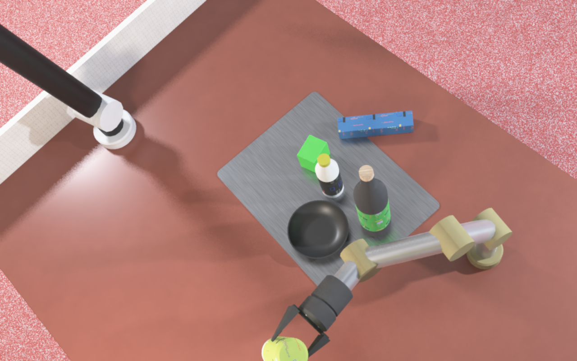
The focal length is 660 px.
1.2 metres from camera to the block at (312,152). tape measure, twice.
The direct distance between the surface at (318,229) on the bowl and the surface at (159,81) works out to 0.49 metres.
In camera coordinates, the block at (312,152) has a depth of 1.2 metres.
